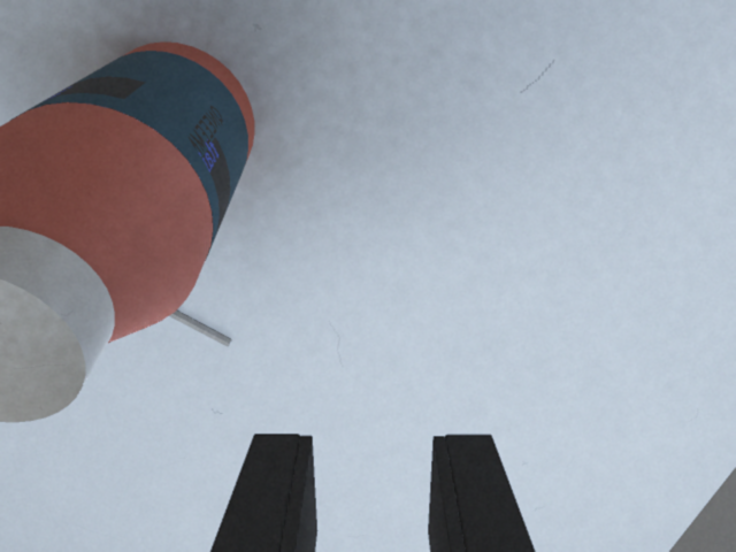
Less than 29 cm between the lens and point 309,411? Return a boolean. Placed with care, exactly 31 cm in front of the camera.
False
